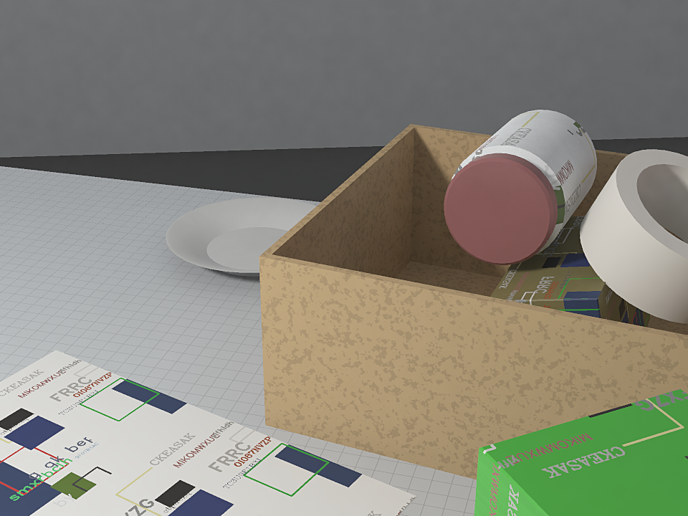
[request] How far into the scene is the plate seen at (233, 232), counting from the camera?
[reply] 93.7 cm
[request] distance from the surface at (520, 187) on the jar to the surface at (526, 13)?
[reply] 254.4 cm
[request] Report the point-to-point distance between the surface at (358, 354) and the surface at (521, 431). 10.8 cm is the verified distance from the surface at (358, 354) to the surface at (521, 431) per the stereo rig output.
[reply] 10.8 cm
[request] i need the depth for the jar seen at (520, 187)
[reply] 68.4 cm
